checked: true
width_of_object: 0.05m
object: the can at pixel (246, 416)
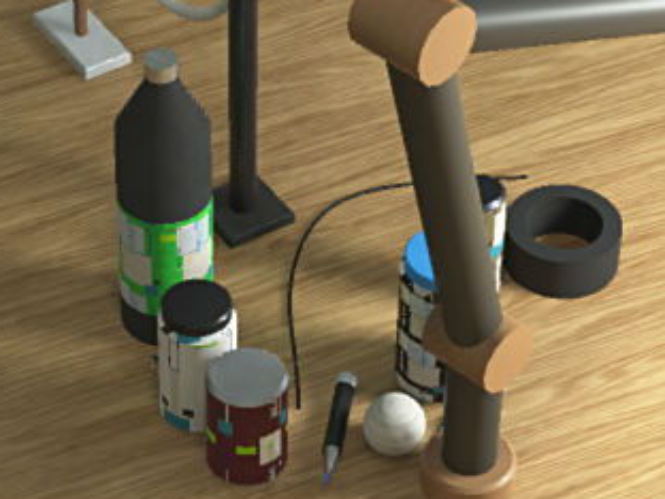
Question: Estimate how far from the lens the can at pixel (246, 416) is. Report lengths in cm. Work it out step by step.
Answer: Physical size ≈ 5.0 cm (from the question)
Edge pixels: (205, 416), (286, 416)
Size in the image = 286 − 205 = 81 px
Focal length ≈ 3110 px
Distance = focal length × physical size / size in the image = 3110 × 5.0 / 81 = 192.0 cm
